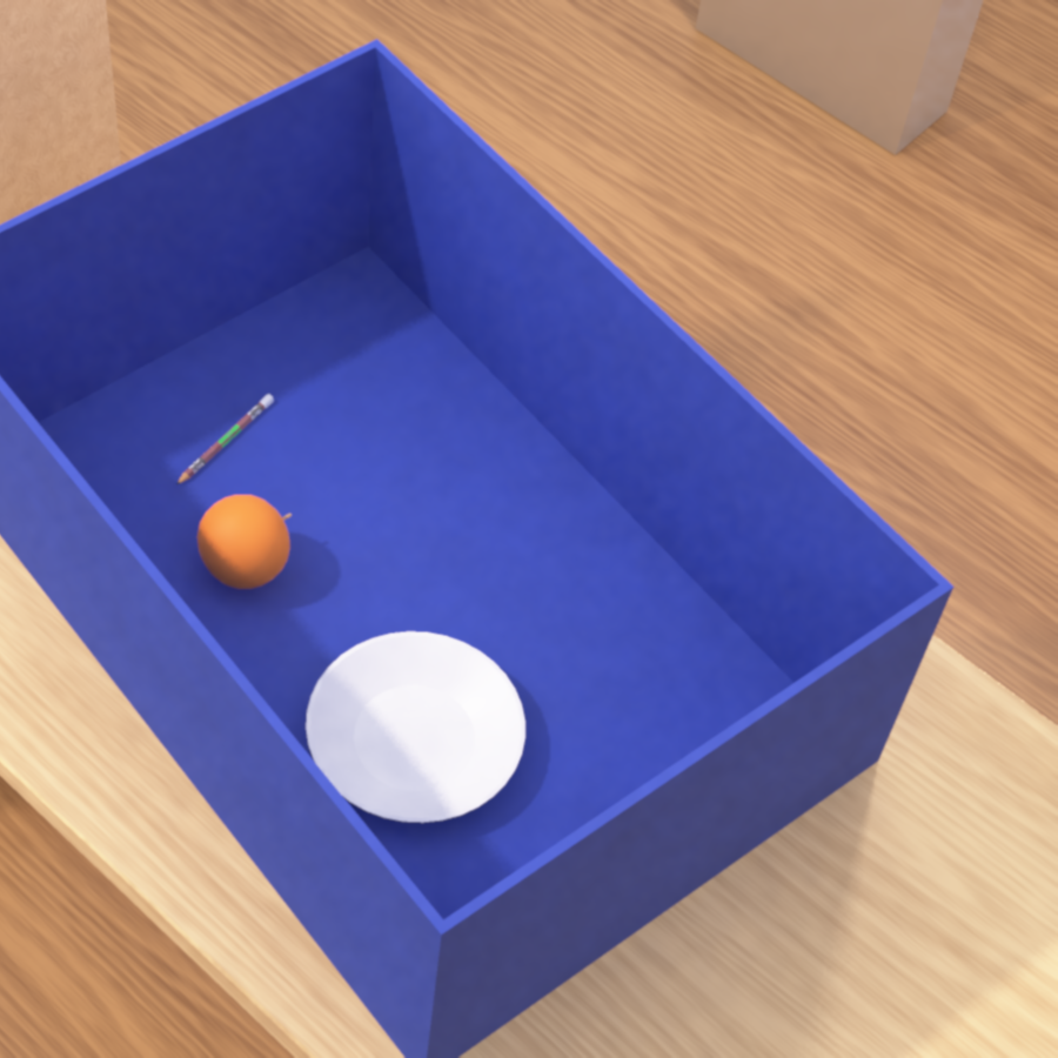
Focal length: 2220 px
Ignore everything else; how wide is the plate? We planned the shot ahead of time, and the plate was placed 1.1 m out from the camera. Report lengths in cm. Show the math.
Distance from the camera = 110.0 cm, as given
Endpoints: (307, 727), (523, 727)
Apparent span = 523 − 307 = 216 px
True span = distance from the camera × apparent span ÷ focal length = 110.0 × 216 ÷ 2220 = 10.7 cm
